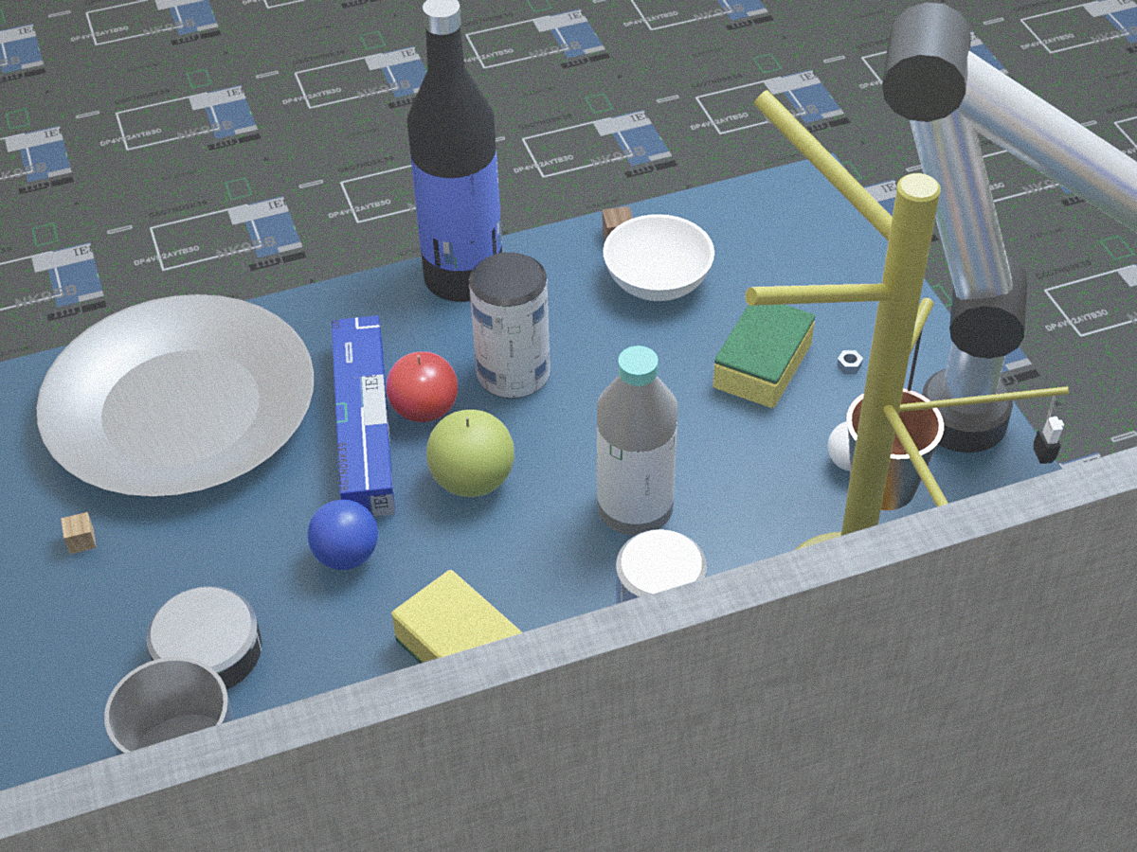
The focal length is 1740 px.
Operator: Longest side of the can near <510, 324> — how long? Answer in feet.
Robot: 0.4
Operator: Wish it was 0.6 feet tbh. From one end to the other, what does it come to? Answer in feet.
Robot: 0.4
